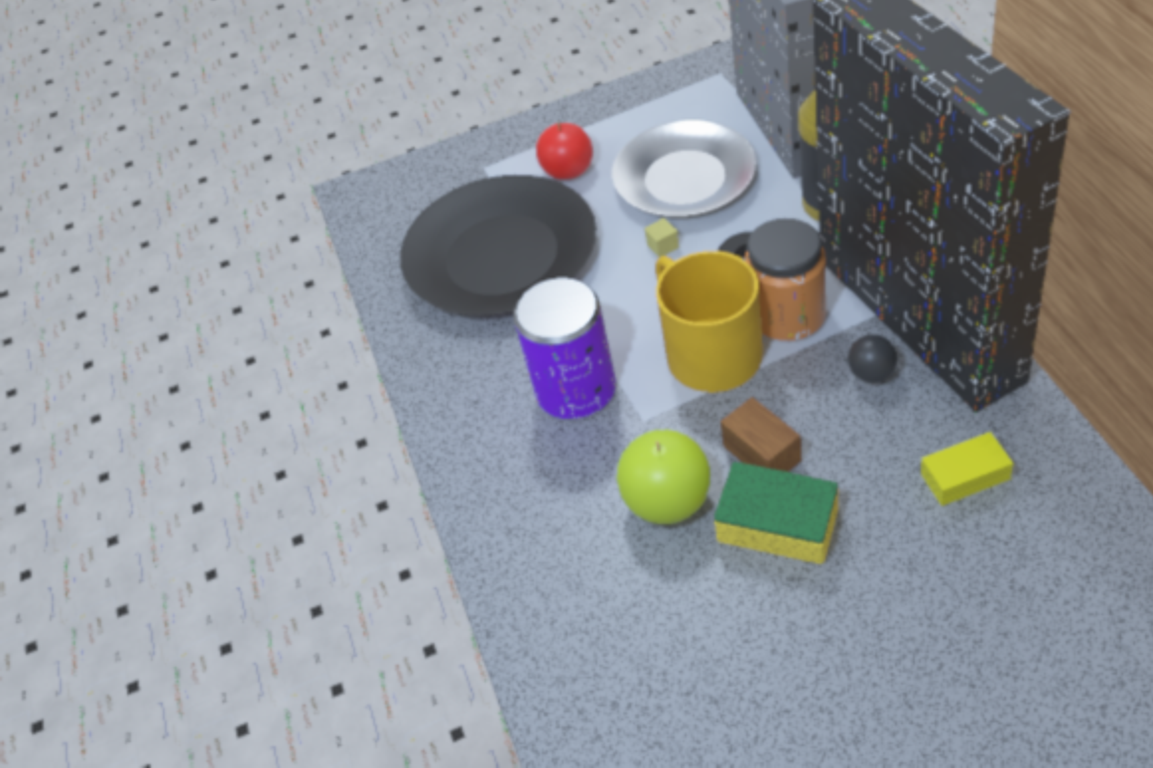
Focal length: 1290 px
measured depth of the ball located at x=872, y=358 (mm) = 1100
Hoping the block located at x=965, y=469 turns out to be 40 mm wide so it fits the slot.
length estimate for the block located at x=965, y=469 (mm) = 67
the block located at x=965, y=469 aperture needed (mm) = 39
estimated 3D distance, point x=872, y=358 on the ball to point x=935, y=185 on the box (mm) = 181
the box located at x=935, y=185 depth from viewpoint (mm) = 984
